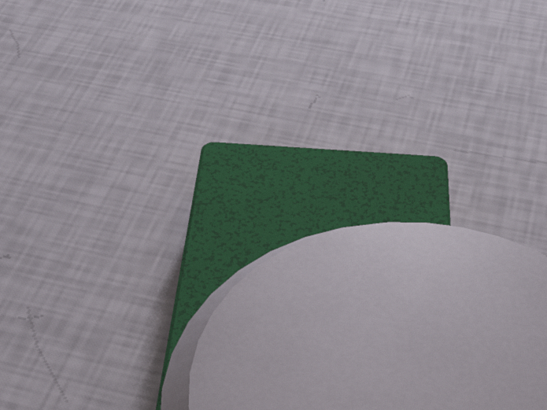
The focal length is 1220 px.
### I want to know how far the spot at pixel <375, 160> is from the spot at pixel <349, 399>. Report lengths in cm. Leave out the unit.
17.1

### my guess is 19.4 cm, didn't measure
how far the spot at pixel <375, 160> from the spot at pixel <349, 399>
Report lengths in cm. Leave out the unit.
17.1

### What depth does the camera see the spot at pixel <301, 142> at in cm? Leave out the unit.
37.4

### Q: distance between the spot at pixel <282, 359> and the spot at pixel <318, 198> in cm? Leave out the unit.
15.2

